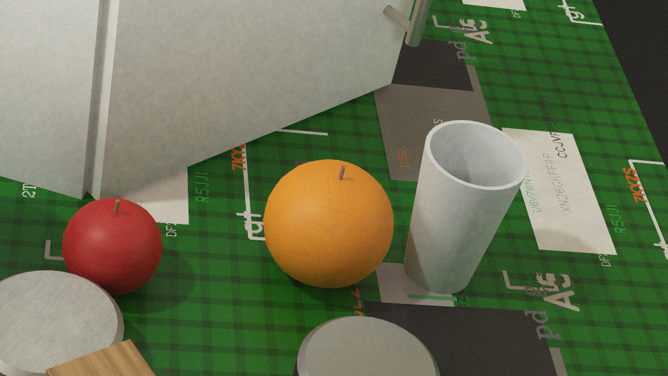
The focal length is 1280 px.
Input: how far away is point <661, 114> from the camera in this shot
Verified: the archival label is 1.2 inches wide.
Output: ~86.1 inches
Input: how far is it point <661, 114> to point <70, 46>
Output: ~62.6 inches
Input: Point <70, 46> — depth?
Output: ~30.2 inches
